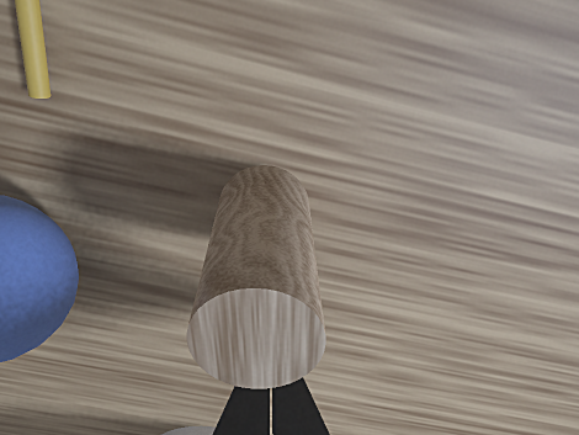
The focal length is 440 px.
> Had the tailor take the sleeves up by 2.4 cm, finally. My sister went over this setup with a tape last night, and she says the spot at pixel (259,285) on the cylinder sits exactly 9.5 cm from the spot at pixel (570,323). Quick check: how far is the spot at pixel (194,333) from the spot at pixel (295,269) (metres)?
It comes to 0.016 metres.
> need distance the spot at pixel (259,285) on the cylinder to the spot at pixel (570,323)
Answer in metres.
I'll go with the given 0.095 metres.
